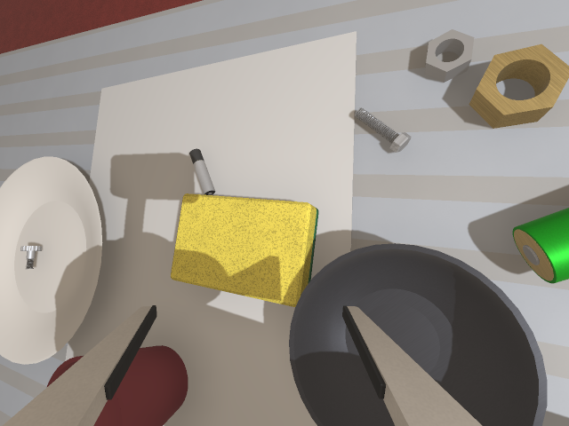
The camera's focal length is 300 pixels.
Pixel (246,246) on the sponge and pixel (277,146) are 9 centimetres apart.
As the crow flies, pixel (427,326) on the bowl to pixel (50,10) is 279 centimetres.
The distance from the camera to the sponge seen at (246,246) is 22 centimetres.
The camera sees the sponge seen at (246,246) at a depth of 22 centimetres.
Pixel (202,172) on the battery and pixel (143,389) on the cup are 17 centimetres apart.
